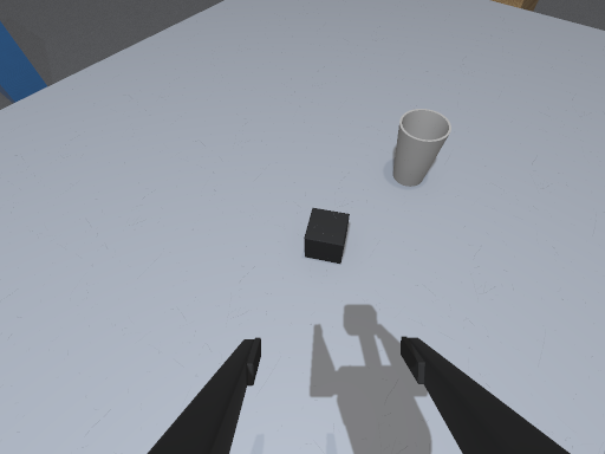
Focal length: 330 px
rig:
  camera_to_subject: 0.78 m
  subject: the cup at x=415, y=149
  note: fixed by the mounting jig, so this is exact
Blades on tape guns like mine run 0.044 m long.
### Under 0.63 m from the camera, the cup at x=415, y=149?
no

